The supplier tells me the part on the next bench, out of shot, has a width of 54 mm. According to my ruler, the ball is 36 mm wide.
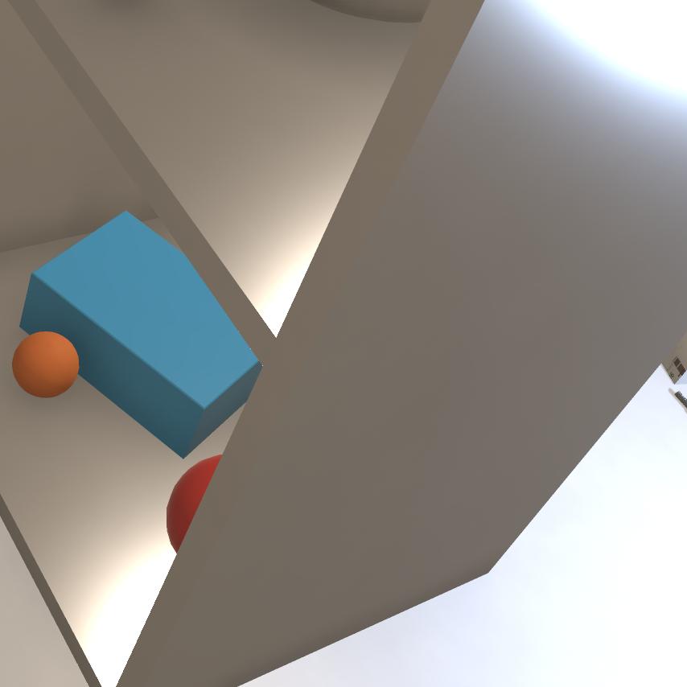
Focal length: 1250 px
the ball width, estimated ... 36 mm.
